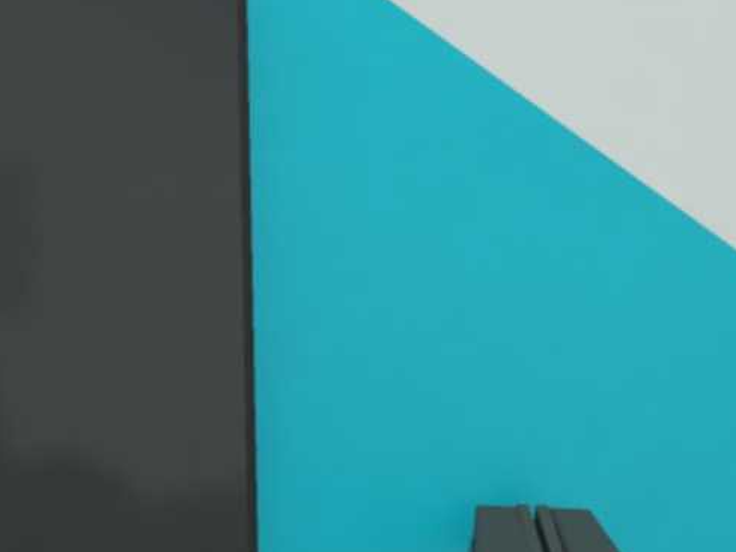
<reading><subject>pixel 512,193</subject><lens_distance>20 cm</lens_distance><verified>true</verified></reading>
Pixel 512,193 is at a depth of 20 cm.
